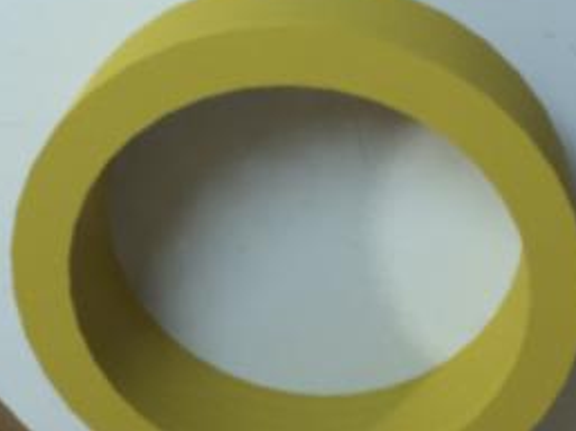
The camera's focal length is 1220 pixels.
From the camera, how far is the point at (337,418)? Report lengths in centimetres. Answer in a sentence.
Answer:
I'd estimate 23.6cm.
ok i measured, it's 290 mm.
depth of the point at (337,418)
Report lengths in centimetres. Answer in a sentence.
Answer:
No need to estimate: it's 29cm.
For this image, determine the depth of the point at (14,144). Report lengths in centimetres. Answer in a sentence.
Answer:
It's 27.6cm away.
